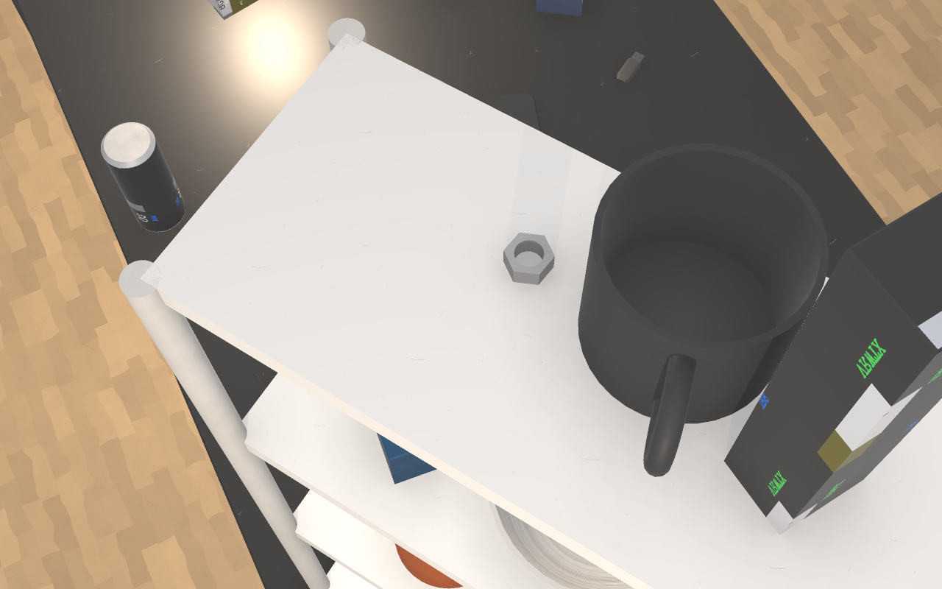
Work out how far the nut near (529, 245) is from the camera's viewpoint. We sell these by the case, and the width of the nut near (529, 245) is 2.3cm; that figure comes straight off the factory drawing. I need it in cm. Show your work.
Physical size = 2.3 cm (as stated)
Edges: (503, 255), (553, 261)
Apparent size = sqrt((553 - 503)^2 + (261 - 255)^2) = 50 px
Focal length ≈ 1160 px
Depth = focal length * physical size / apparent size = 1160 * 2.3 / 50 = 53.4 cm
